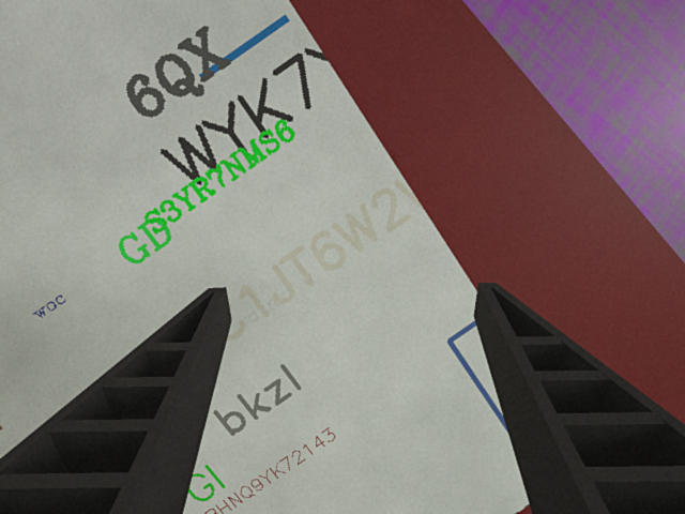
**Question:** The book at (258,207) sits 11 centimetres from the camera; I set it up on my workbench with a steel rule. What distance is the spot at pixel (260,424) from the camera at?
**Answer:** 11.8 centimetres

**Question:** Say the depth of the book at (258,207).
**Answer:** 11 centimetres

